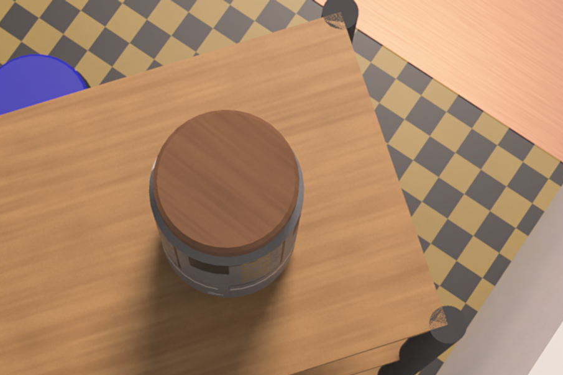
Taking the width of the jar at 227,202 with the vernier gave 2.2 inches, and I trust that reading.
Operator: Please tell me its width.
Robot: 2.2 inches
